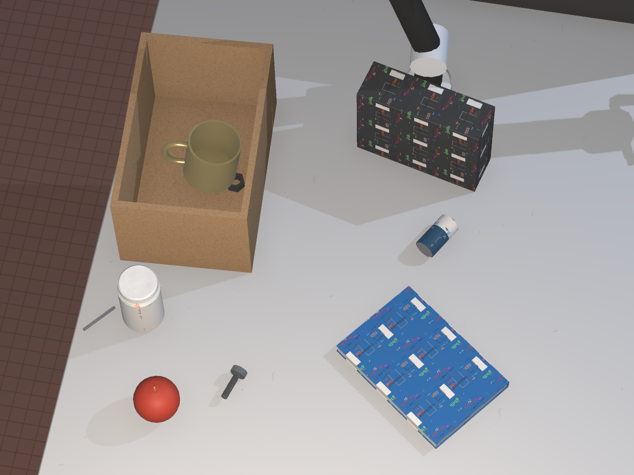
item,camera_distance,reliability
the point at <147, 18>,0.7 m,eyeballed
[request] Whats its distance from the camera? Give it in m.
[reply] ~4.88 m
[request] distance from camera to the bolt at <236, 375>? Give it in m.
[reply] ~3.61 m
